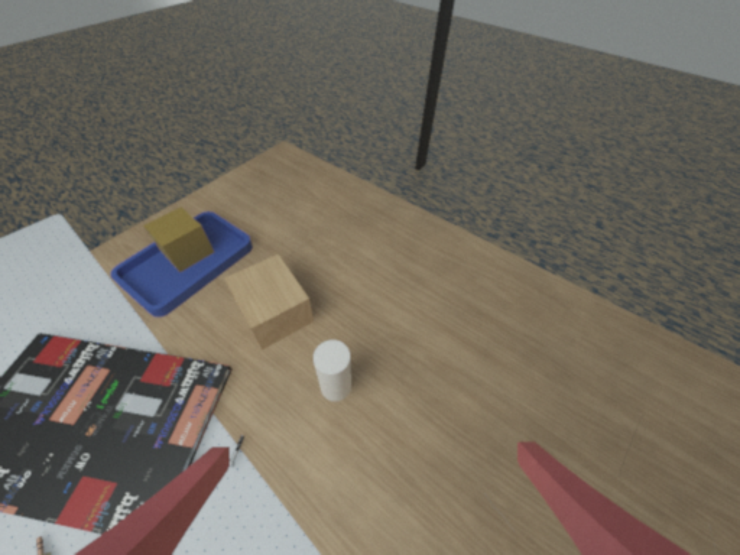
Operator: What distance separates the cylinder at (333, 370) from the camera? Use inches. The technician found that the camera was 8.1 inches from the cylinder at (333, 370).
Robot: 8.1
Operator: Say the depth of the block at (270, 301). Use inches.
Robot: 10
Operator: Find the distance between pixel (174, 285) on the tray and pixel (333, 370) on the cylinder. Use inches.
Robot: 7.4
